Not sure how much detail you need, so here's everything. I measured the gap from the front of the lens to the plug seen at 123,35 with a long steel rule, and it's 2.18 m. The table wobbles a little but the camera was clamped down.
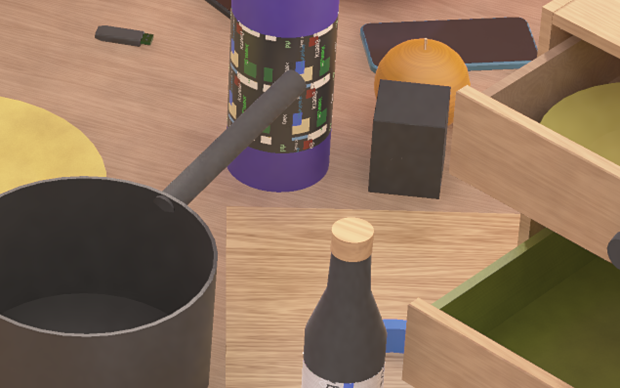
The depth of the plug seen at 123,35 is 2.18 m.
